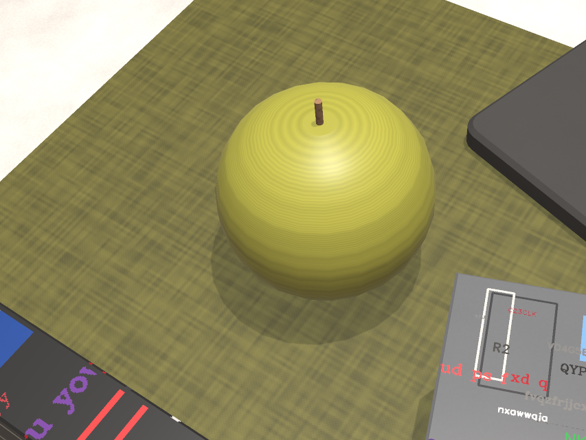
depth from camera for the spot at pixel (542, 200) The distance between the lens and the spot at pixel (542, 200) is 14.1 inches.
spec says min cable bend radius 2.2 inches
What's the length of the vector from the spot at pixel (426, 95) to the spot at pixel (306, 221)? Measured point to point, the spot at pixel (426, 95) and the spot at pixel (306, 221) are 5.3 inches apart.
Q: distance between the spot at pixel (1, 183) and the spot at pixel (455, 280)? From the spot at pixel (1, 183) to the spot at pixel (455, 280) it is 8.5 inches.
